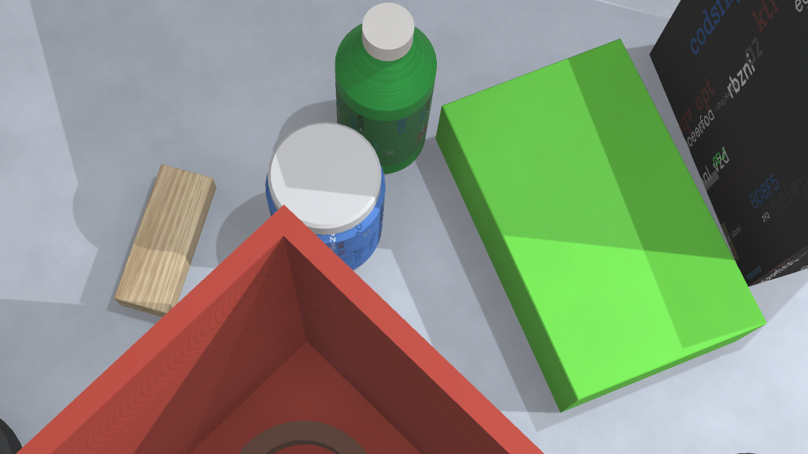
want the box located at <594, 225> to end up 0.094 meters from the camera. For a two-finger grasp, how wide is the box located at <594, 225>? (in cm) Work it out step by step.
Depth ≈ 63.8 cm
Endpoints: (494, 266), (690, 177)
Size in the image = √((690 − 494)² + (266 − 177)²) = 215 px
Focal length ≈ 960 px
True size = depth × size in the image ÷ focal length = 63.8 × 215 ÷ 960 = 14.3 cm
